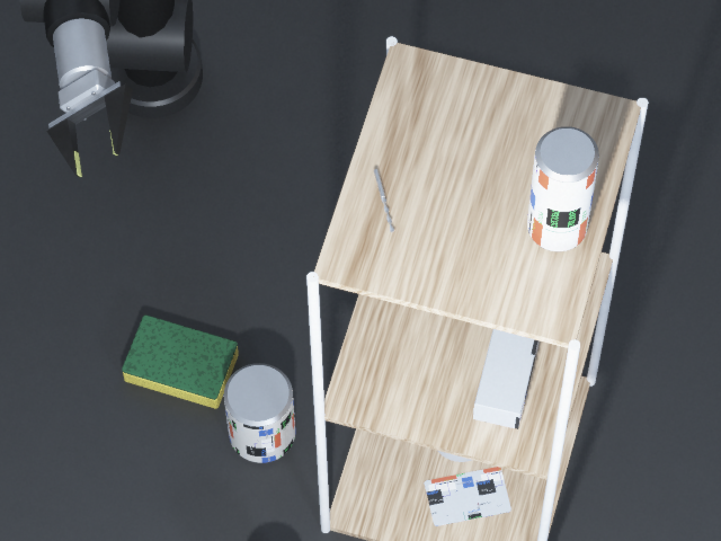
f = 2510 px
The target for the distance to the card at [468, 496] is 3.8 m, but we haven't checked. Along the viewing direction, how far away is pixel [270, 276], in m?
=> 2.86 m
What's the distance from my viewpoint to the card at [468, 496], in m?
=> 2.73 m
